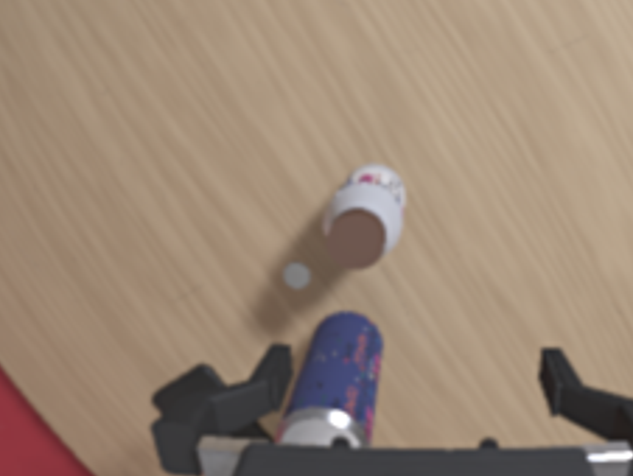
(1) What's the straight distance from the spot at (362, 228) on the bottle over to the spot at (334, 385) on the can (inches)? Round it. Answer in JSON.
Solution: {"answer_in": 4}
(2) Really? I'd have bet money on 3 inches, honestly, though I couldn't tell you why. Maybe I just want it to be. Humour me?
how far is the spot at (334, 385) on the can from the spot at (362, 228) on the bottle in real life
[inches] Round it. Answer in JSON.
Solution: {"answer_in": 4}
